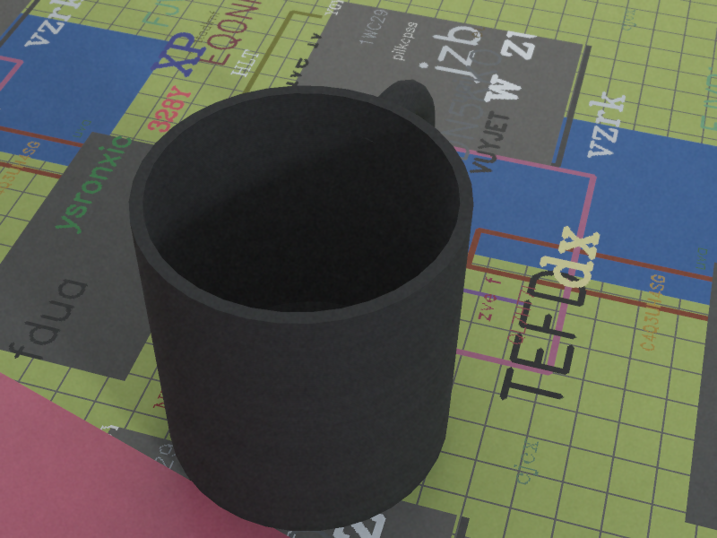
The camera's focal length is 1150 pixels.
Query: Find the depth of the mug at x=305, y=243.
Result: 32 cm
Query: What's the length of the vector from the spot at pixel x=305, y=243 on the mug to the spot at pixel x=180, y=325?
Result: 8 cm
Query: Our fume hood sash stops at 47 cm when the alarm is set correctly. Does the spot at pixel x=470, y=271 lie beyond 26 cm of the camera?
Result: yep
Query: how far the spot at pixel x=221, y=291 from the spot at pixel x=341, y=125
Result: 6 cm
